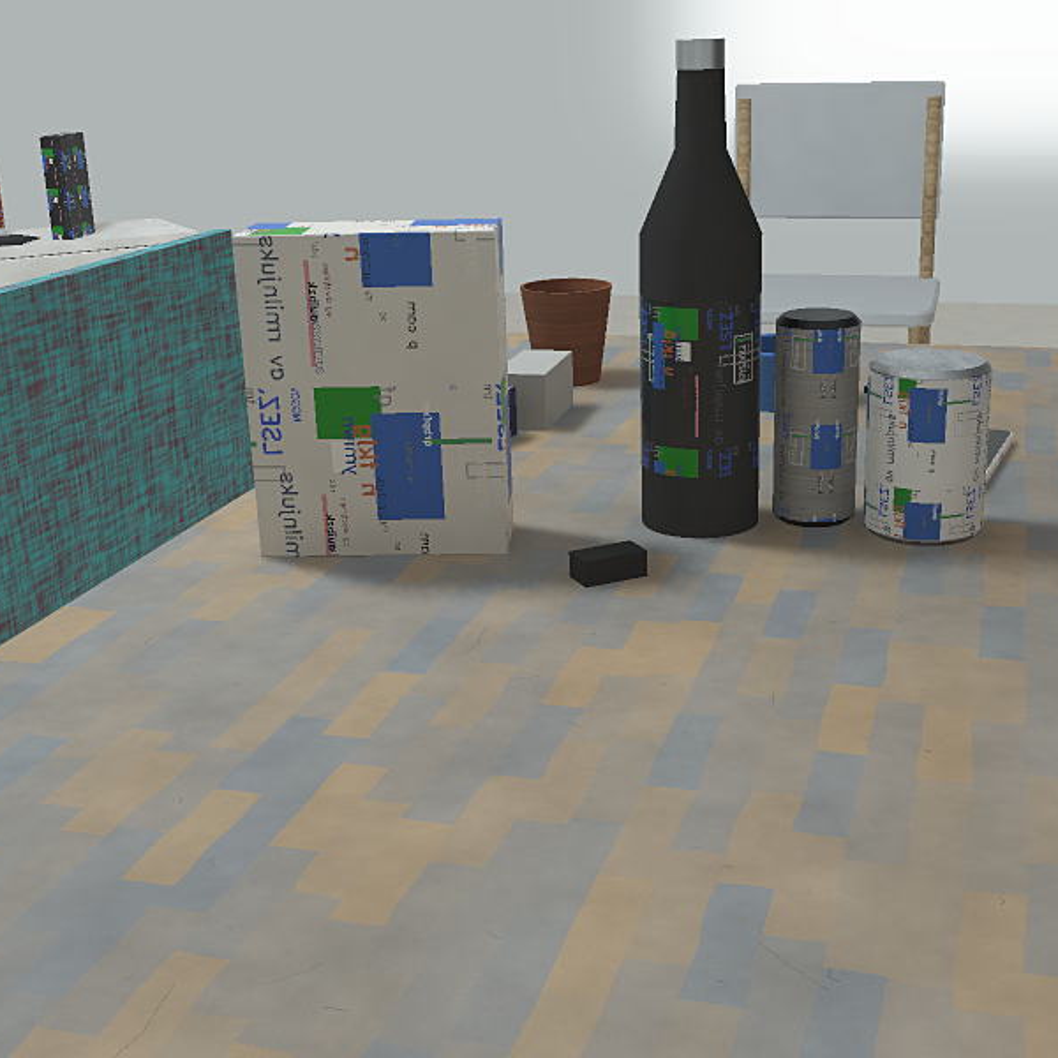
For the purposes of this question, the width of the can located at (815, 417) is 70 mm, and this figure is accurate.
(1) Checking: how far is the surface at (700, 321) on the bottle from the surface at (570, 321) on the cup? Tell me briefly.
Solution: It comes to 595 mm.
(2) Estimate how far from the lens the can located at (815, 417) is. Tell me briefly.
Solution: It's 1302 mm away.
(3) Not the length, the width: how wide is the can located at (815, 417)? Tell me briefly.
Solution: 70 mm
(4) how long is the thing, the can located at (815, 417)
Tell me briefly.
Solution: 186 mm.
